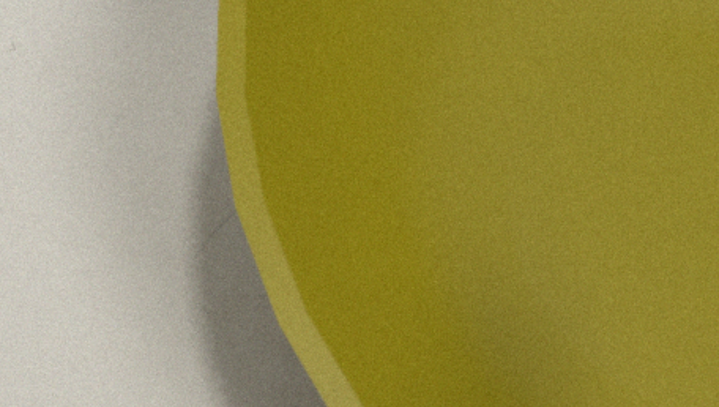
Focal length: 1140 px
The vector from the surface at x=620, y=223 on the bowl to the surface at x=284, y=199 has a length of 6 cm.
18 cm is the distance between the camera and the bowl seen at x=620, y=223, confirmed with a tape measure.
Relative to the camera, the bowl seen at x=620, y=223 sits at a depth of 18 cm.
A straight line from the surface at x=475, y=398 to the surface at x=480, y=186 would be 4 cm long.
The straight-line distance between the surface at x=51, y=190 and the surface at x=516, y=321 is 7 cm.
